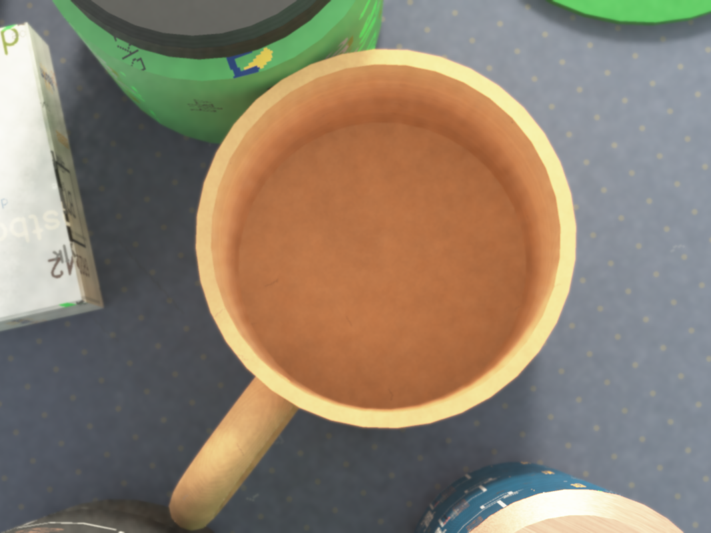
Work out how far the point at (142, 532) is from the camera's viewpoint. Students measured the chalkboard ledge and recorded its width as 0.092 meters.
0.371 meters.

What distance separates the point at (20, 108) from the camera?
That's 0.417 meters.

